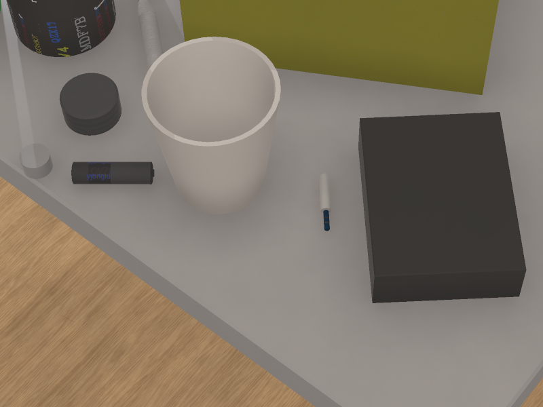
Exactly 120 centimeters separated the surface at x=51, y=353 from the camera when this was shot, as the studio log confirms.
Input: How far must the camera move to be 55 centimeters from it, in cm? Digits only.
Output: 65
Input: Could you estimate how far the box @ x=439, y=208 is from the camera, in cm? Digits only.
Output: 58.3
